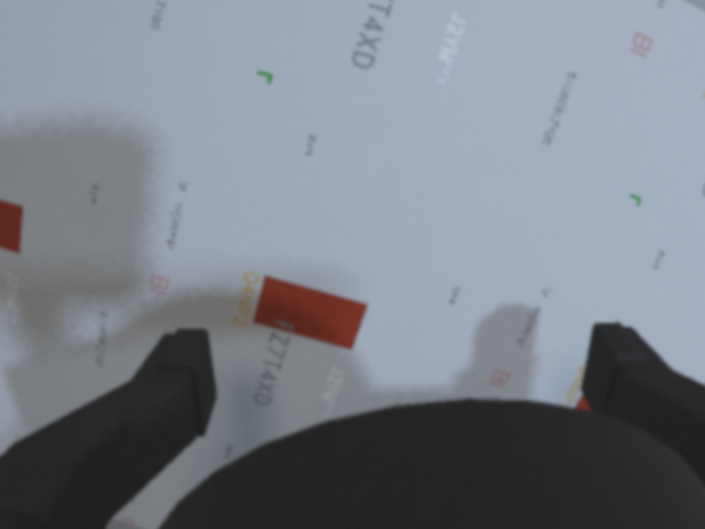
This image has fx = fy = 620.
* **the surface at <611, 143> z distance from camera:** 143mm
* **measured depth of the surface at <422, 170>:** 147mm
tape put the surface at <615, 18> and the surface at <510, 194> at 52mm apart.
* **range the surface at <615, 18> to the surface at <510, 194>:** 52mm
